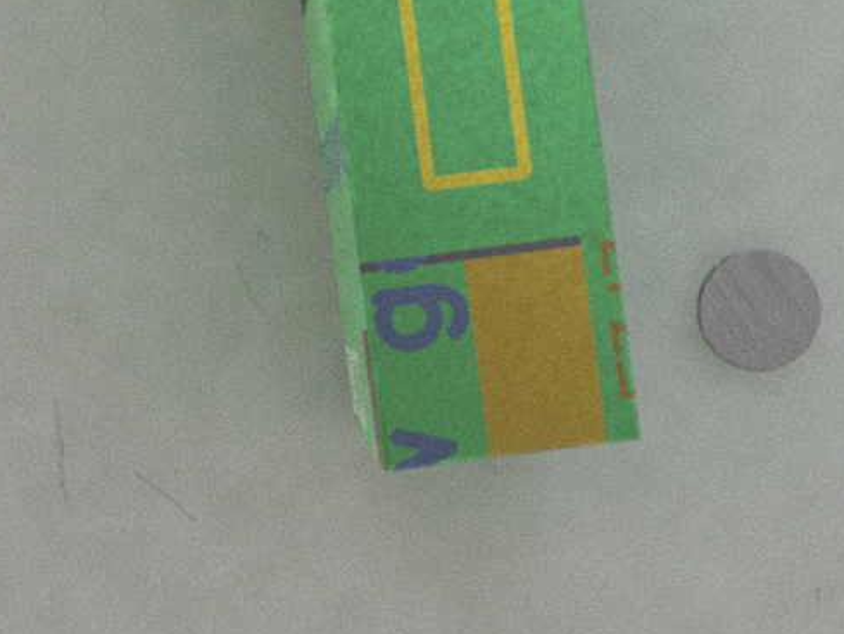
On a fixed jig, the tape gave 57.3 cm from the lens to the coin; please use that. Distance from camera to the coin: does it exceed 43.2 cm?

Yes.

